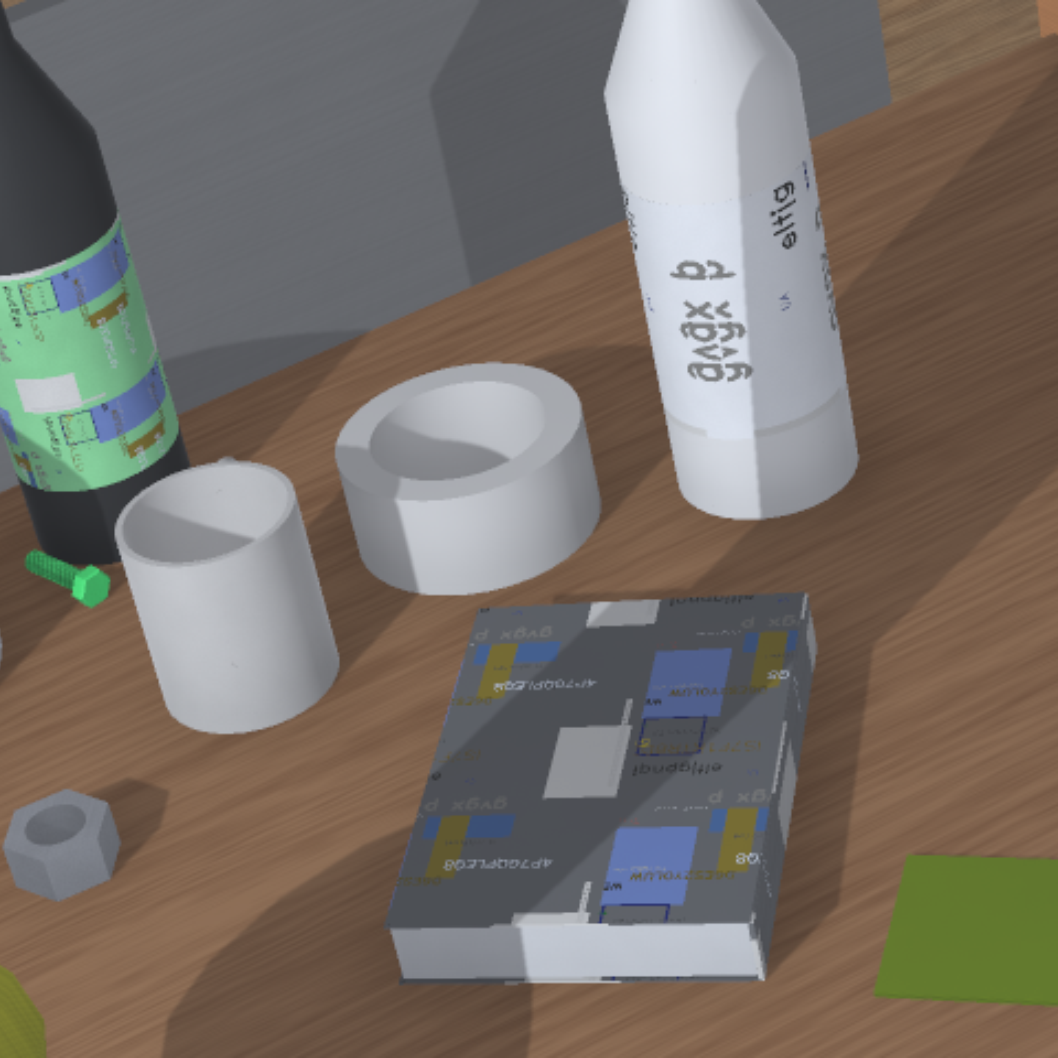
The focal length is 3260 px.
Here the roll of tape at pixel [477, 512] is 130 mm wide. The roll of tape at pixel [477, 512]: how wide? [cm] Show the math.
Real size ≈ 13.0 cm, as given
So the width is 13.0 cm.
